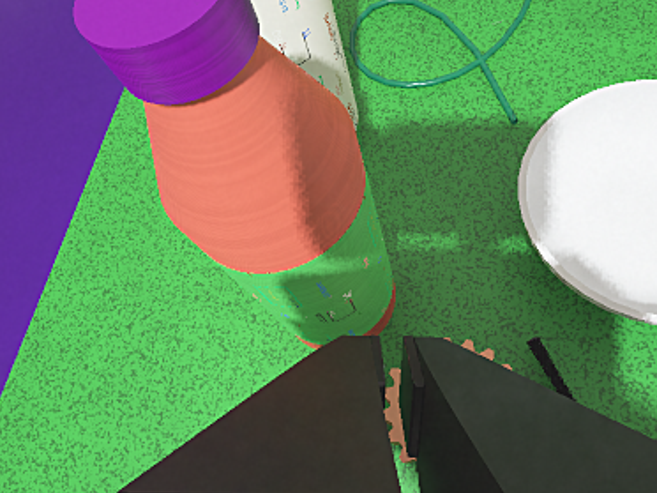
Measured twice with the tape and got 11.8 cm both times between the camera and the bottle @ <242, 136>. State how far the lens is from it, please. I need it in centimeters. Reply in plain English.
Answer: It's 11.8 cm away.
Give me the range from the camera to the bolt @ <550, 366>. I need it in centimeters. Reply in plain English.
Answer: Depth: 21.7 cm.
